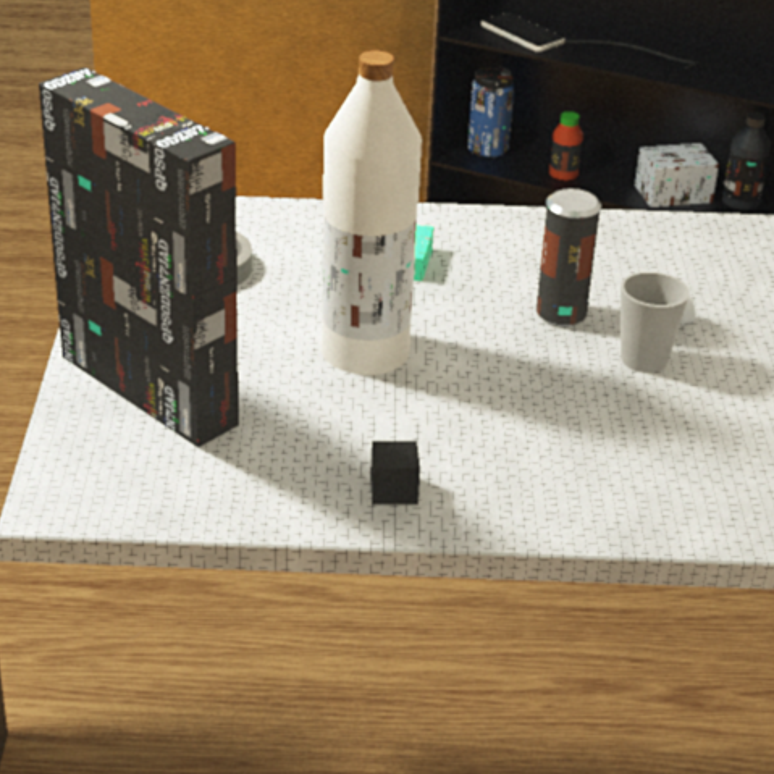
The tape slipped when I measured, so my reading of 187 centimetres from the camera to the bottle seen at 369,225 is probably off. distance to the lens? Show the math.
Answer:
Actual size ~ 8.5 cm
Opposite edges: (323, 212), (415, 214)
Size in the image = sqrt((415 - 323)**2 + (214 - 212)**2) = 92 px
Focal length ~ 1660 px
Distance = focal length * actual size / size in the image = 1660 * 8.5 / 92 = 153.4 cm
